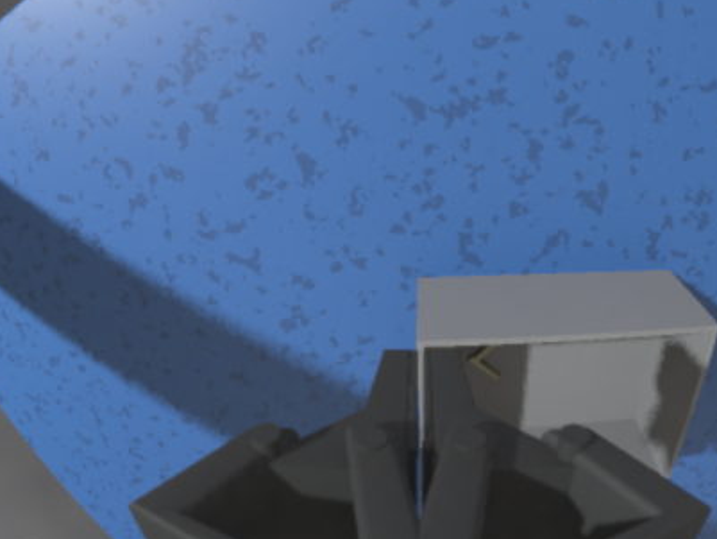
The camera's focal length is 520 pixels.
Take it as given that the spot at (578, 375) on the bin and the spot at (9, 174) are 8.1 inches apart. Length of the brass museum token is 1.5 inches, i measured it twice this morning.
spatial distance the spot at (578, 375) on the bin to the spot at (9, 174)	8.1 inches
